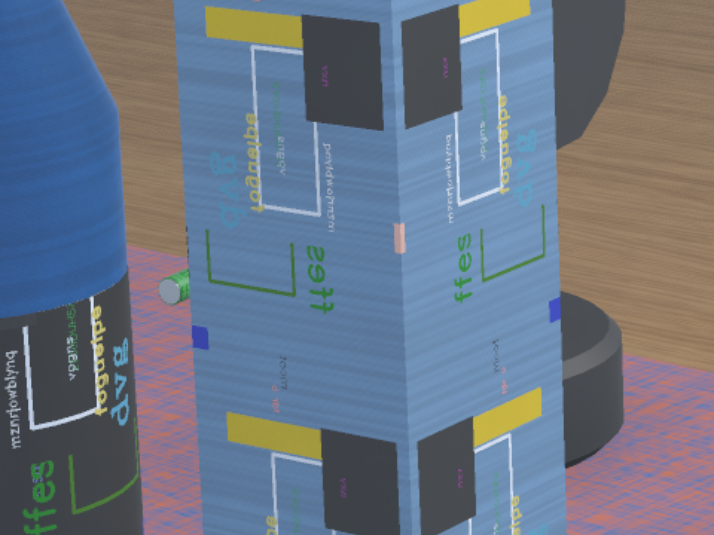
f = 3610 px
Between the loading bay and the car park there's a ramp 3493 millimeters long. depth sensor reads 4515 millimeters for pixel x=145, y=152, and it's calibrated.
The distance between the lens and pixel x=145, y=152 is 4515 millimeters.
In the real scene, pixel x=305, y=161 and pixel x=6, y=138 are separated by 163 millimeters, point to point.
